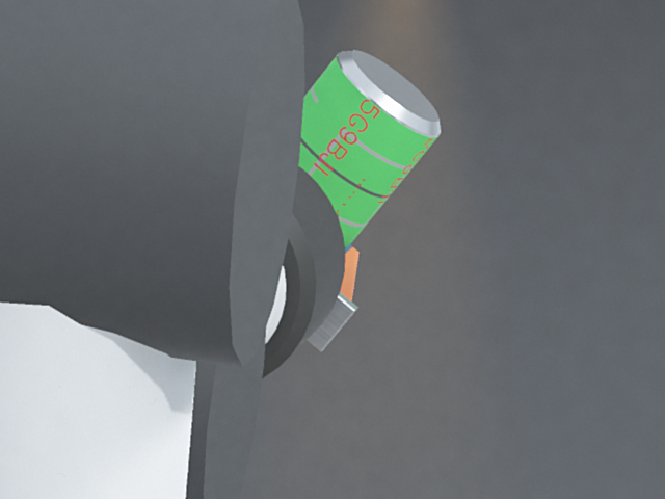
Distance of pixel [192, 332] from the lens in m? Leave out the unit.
0.517
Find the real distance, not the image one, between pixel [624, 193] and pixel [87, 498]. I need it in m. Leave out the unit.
2.361
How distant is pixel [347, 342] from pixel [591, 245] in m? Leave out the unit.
0.369
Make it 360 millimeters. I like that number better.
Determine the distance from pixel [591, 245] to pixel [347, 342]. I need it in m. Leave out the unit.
0.369
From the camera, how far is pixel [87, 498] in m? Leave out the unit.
0.535
